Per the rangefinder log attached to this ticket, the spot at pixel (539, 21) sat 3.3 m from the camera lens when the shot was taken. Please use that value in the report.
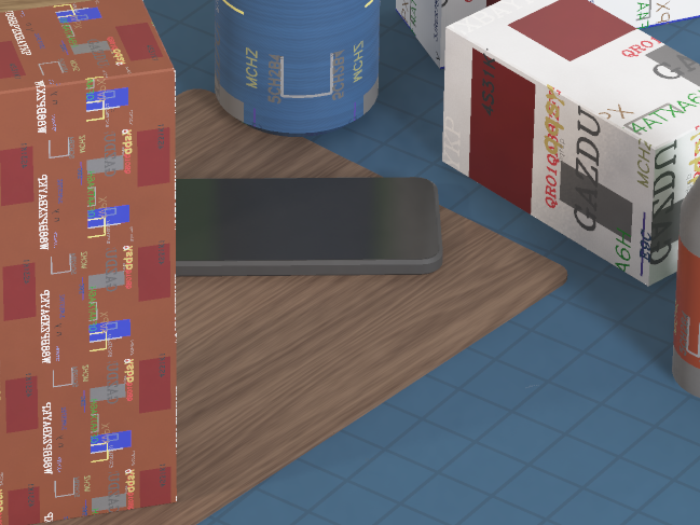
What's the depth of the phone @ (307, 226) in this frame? About 3.27 m.
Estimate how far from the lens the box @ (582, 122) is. About 3.23 m.
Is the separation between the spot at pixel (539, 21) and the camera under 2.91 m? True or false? False.
